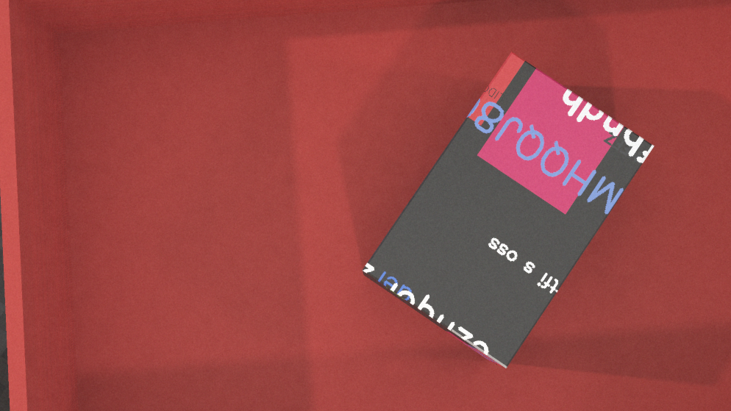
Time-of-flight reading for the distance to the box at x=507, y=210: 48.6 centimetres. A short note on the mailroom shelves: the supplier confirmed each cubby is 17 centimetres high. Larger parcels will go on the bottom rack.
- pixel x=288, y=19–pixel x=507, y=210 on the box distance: 17.7 centimetres.
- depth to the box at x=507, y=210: 48.6 centimetres.
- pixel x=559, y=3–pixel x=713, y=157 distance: 12.3 centimetres.
